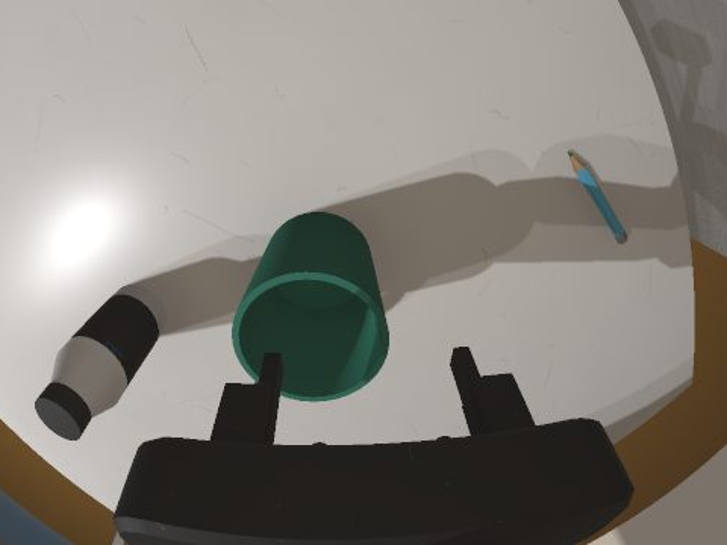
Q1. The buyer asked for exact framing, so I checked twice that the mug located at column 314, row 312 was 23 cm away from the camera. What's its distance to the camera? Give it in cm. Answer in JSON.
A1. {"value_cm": 23}

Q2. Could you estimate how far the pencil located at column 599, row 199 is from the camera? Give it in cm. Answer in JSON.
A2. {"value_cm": 21}

